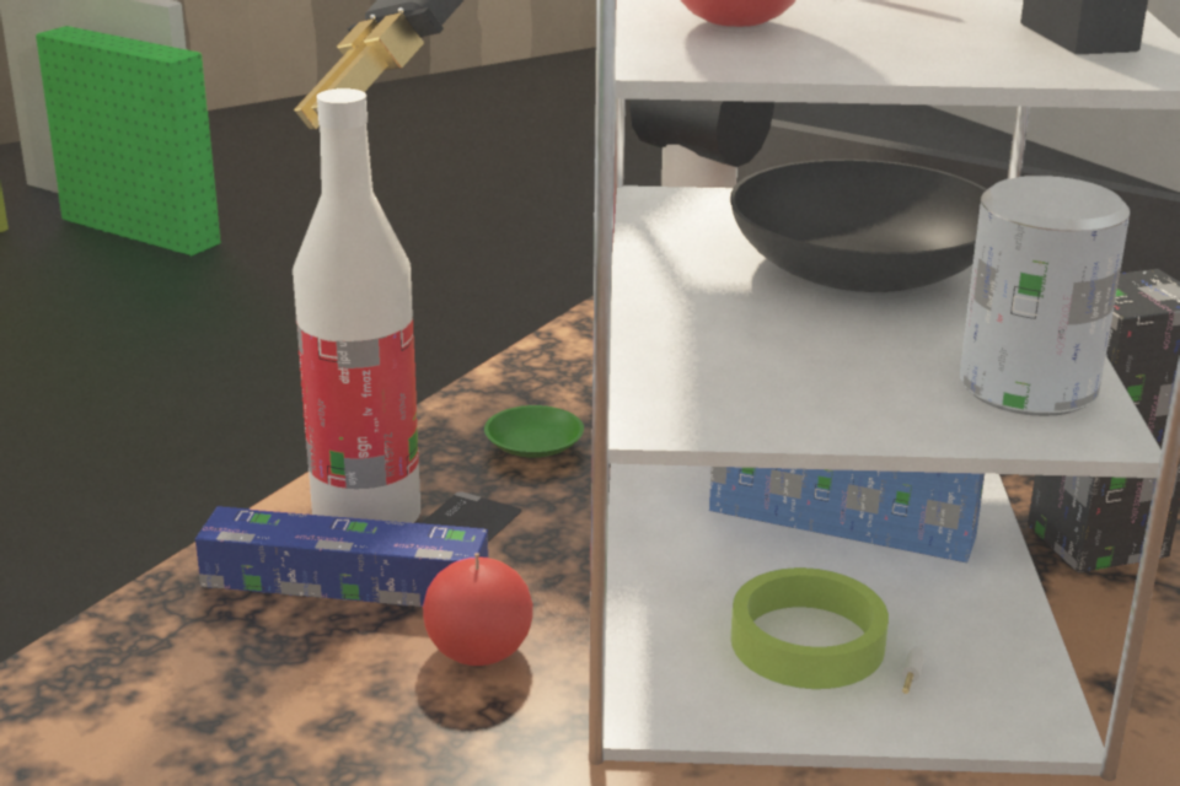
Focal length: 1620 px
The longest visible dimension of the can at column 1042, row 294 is 4.9 inches.
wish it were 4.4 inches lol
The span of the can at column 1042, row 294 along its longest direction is 4.9 inches.
